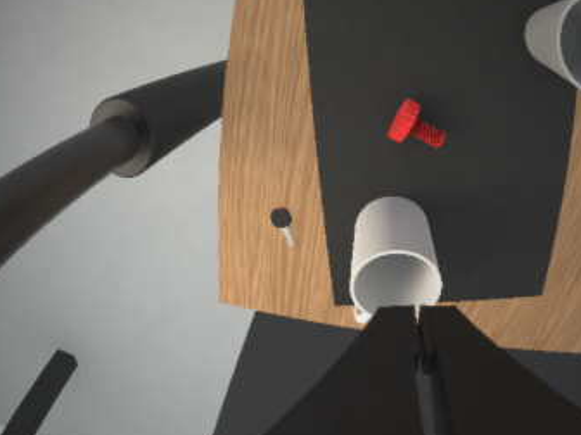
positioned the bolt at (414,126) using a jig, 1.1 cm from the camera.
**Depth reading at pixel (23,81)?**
Approximately 143.5 cm.

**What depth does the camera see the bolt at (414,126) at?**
I think there's been a mix-up: it looks like 31.6 cm, not 1.1 cm.

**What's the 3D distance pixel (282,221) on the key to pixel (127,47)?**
Approximately 124.3 cm.

